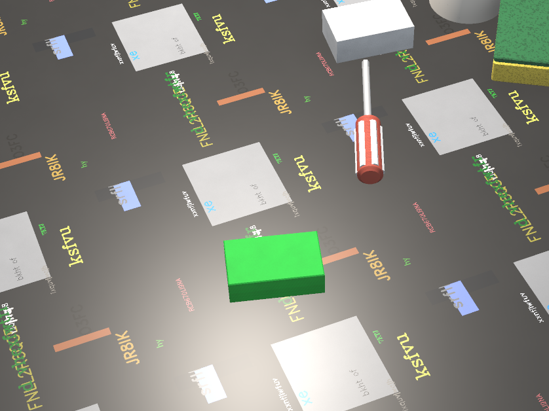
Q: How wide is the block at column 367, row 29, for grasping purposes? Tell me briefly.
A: Probably around 5cm.
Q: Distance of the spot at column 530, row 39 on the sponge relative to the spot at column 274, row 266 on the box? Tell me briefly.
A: 36cm
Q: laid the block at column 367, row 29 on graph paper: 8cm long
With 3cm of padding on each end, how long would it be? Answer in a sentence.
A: It works out to 14cm.
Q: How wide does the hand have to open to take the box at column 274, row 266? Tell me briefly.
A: 5cm wide.
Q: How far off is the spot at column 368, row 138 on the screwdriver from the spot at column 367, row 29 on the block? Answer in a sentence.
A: I get 14cm.
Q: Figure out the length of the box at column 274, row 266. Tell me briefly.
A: 7cm end to end.
